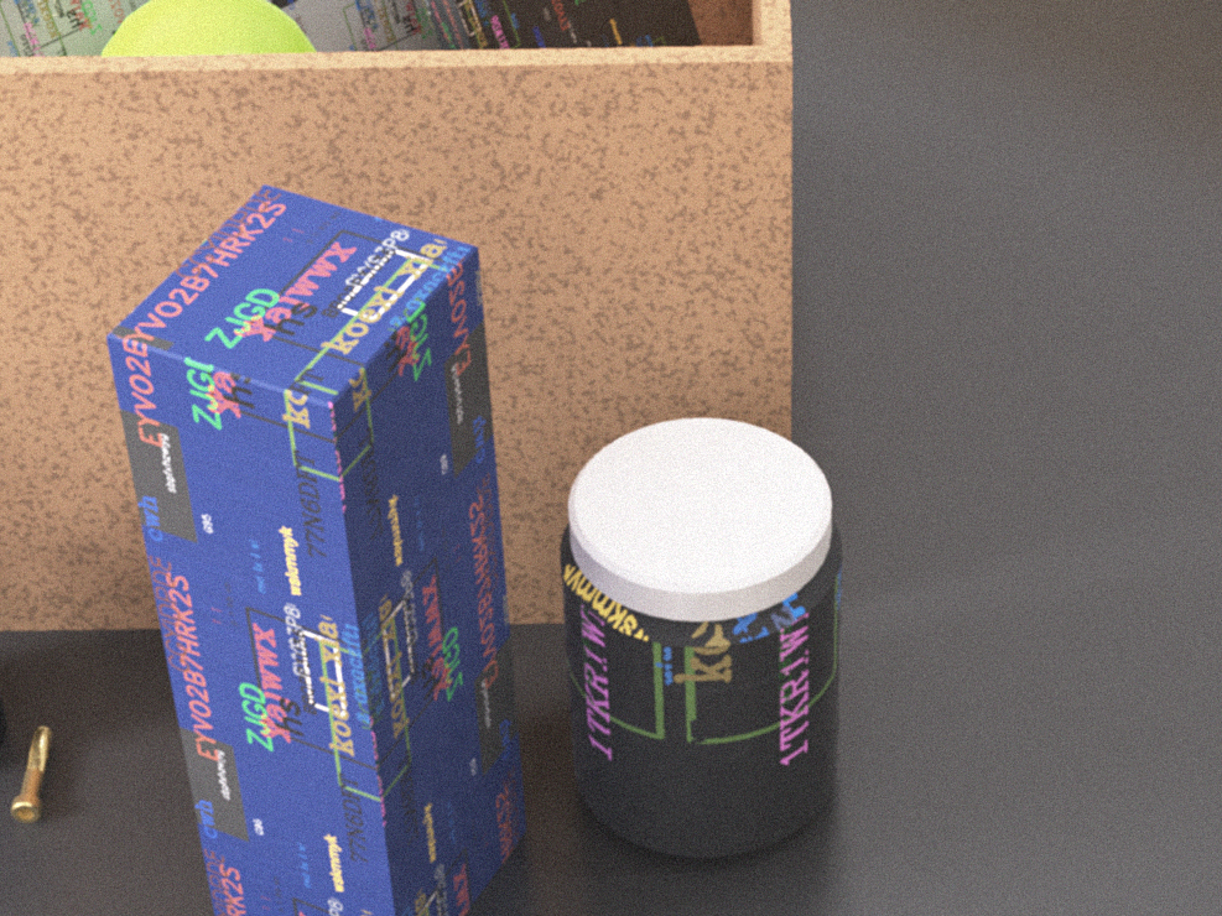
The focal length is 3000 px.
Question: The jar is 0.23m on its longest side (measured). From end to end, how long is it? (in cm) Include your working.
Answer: Physical size = 23.0 cm (your figure)
Answer: 23.0 cm
